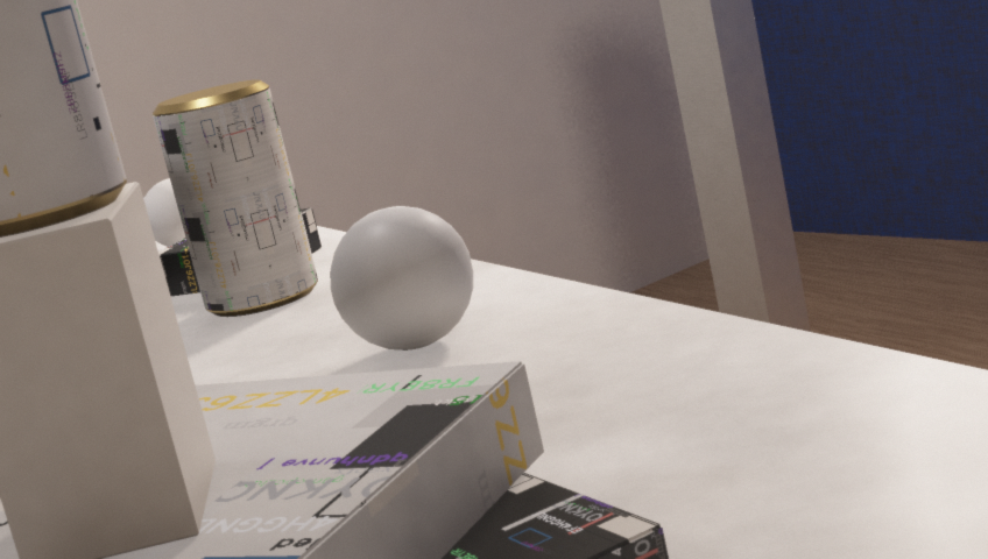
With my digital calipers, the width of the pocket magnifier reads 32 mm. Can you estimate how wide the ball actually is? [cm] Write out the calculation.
Depth: about 73.2 cm
Opposite edges: (330, 278), (472, 278)
Apparent size = 472 - 330 = 142 px
Focal length: about 1610 px
Physical size = depth * apparent size / focal length = 73.2 * 142 / 1610 = 6.5 cm
